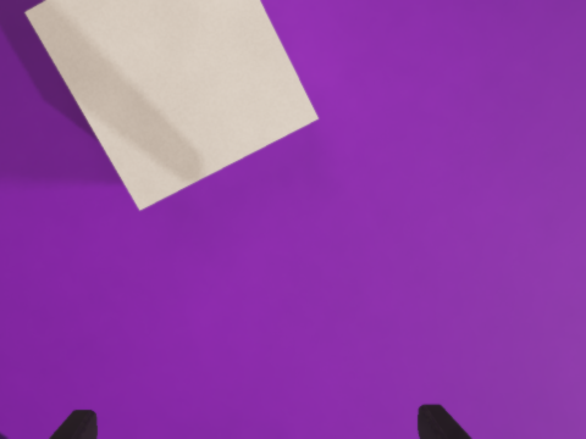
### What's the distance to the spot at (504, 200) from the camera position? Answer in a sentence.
In camera coordinates, the spot at (504, 200) has a depth of 250 millimetres.

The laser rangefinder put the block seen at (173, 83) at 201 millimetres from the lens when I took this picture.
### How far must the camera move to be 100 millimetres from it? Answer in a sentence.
That would be 101 millimetres.

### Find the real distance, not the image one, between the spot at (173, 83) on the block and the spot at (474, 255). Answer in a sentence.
Going straight from the spot at (173, 83) on the block to the spot at (474, 255) covers 121 millimetres.

